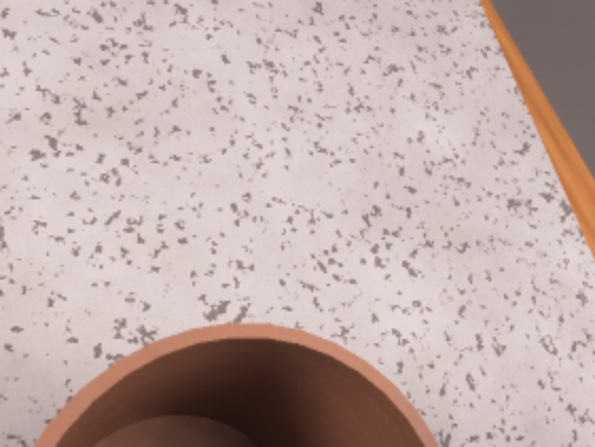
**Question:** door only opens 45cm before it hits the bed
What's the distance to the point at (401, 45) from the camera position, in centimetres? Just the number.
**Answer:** 32.2

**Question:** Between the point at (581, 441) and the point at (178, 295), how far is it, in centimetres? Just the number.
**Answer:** 17.9

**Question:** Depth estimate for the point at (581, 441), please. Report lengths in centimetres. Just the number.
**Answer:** 25.8

